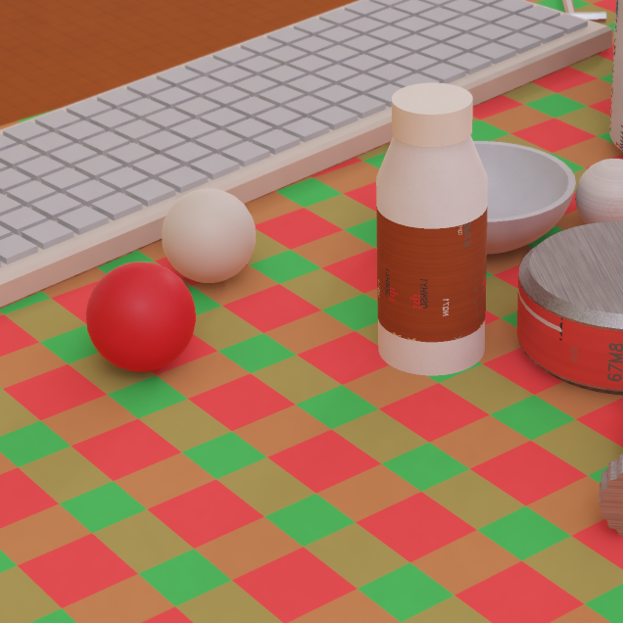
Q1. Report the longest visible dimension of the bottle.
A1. 11.3 cm

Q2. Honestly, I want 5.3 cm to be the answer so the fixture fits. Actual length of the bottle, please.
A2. 11.3 cm

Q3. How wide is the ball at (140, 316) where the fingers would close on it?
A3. 4.2 cm

